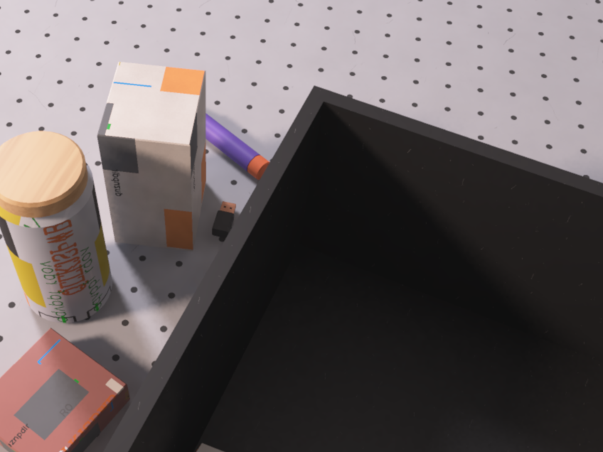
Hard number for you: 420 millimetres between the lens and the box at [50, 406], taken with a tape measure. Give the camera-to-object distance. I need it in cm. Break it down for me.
Distance = 42.0 cm (from the question)
There's nothing to calculate: the depth is 42.0 cm.
